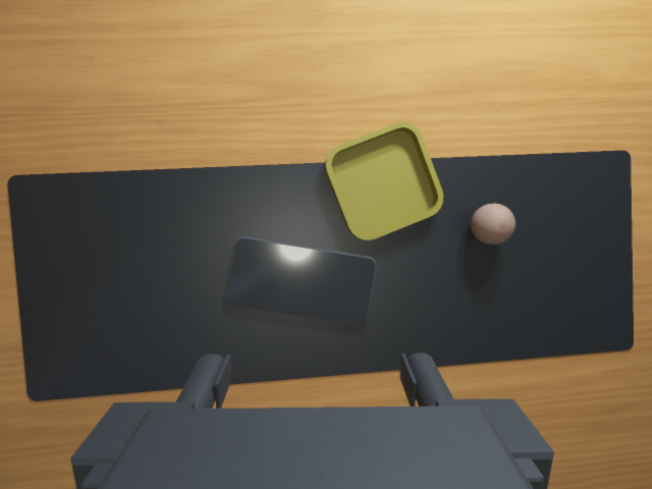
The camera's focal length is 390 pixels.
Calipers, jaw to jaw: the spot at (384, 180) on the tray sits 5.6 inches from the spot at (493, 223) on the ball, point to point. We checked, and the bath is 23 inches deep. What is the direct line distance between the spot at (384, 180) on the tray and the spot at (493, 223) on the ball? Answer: It's 5.6 inches.
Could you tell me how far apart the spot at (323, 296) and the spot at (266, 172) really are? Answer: I get 6.8 inches.
